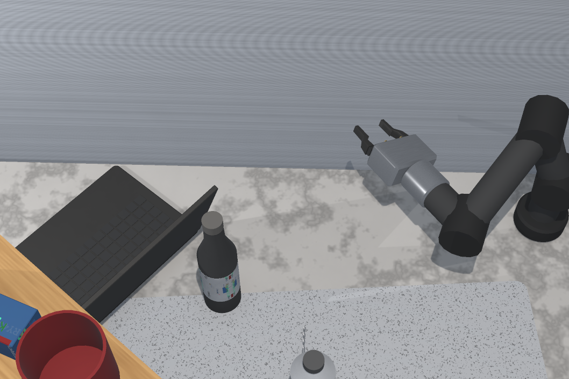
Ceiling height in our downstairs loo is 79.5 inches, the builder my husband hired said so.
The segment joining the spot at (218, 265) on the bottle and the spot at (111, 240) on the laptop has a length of 10.5 inches.
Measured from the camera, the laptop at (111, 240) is 57 inches away.
